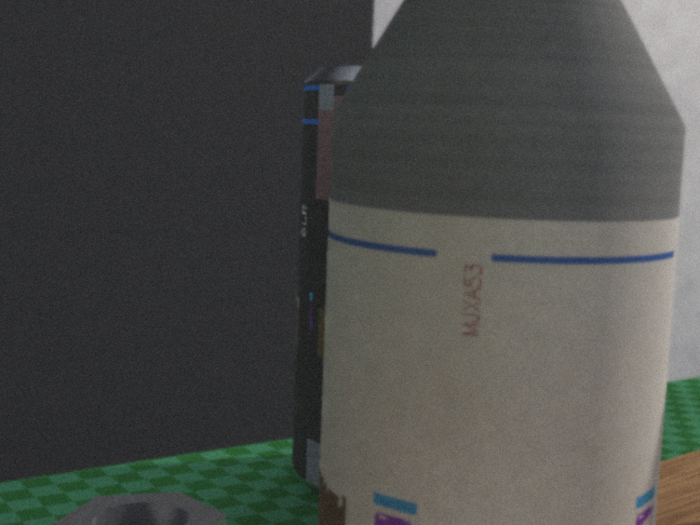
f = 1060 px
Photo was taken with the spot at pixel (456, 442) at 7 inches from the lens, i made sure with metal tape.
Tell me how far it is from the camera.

7 inches

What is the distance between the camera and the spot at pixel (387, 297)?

7 inches

